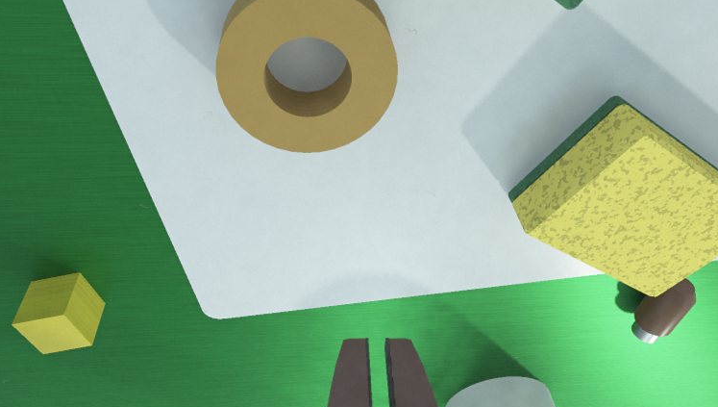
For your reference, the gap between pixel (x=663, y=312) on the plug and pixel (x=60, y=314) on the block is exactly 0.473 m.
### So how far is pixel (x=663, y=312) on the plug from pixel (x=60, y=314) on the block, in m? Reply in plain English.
Measured point to point, pixel (x=663, y=312) on the plug and pixel (x=60, y=314) on the block are 0.473 m apart.

